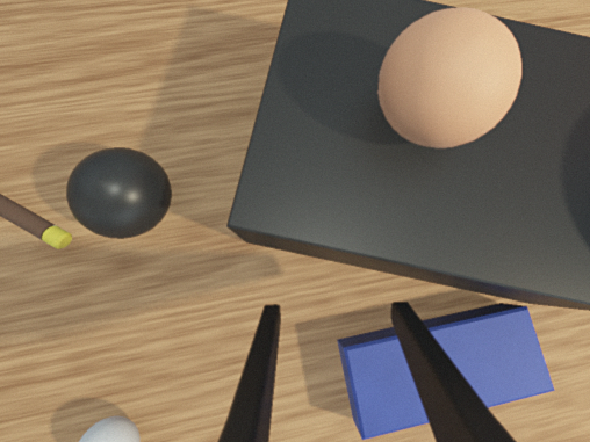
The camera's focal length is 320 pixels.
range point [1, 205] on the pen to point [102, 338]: 0.083 m.
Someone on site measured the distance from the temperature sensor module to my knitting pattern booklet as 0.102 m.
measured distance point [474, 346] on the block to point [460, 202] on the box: 0.072 m.
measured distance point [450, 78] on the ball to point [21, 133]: 0.216 m.
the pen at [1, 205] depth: 0.165 m.
